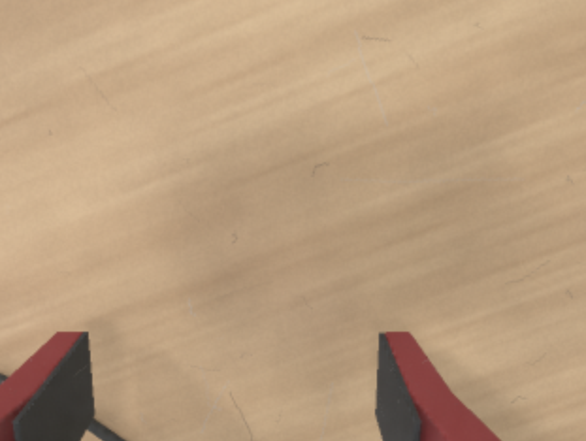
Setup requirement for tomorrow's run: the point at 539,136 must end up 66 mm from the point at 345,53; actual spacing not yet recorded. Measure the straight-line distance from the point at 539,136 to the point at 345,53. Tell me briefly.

Close to 49 mm.

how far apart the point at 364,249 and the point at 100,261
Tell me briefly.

Roughly 64 mm.

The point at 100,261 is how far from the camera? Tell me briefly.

128 mm.

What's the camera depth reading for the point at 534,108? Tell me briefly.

The camera is 122 mm from the point at 534,108.

